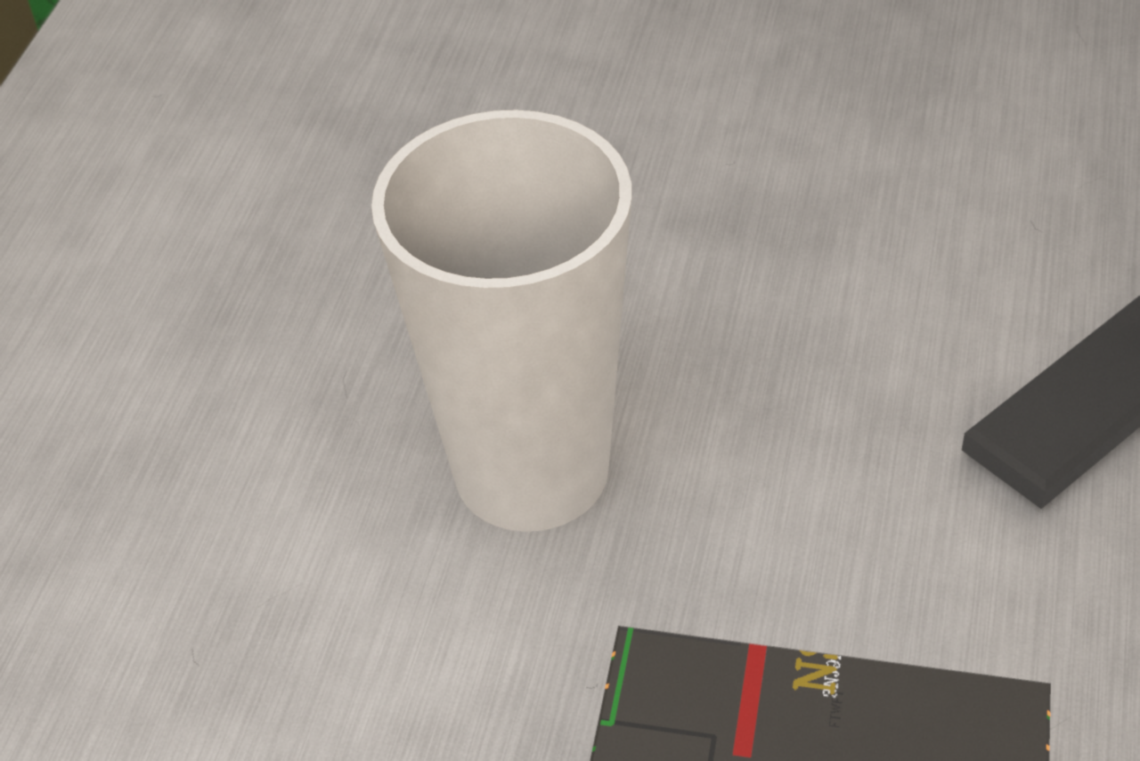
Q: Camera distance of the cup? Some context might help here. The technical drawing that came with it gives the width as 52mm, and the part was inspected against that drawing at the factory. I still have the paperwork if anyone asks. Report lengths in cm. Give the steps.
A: Actual size: about 5.2 cm (your figure)
Endpoints: (414, 351), (624, 286)
Size in pixels = sqrt((624 - 414)^2 + (351 - 286)^2) = 220 px
Focal length: about 1780 px
Distance from the camera = focal length * actual size / size in pixels = 1780 * 5.2 / 220 = 42.1 cm
